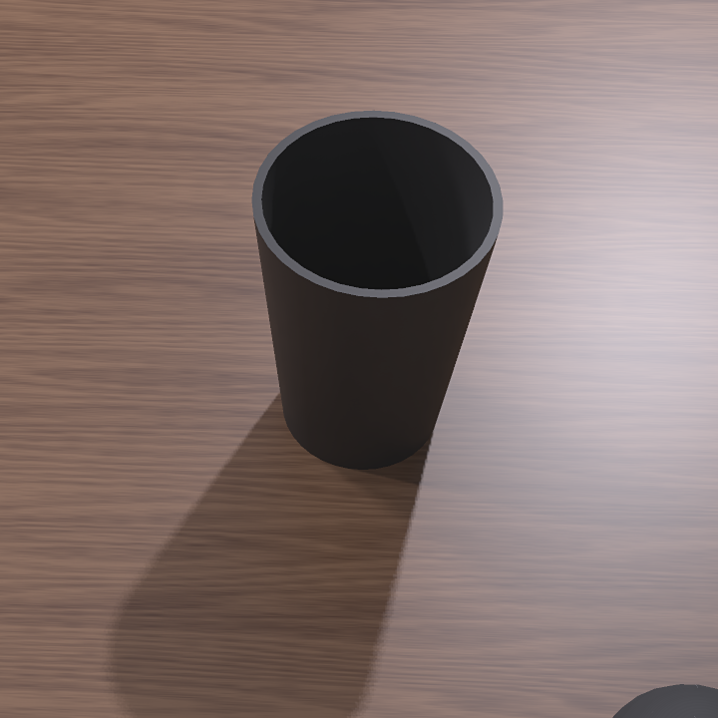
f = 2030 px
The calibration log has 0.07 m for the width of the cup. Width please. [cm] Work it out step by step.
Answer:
Actual size ≈ 7.0 cm, as given
Answer: 7.0 cm
